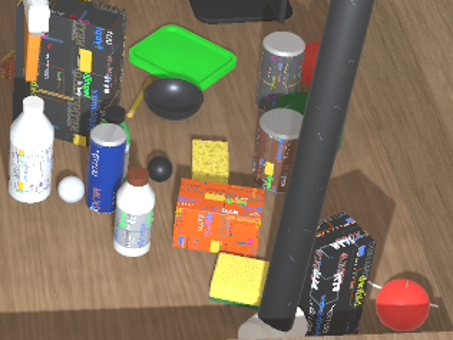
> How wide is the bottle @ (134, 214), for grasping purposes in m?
0.05 m
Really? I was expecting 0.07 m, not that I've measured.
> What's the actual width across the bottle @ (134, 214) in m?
0.05 m
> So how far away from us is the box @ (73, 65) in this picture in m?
2.72 m
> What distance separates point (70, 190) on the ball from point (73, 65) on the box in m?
0.19 m
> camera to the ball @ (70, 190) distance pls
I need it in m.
2.67 m
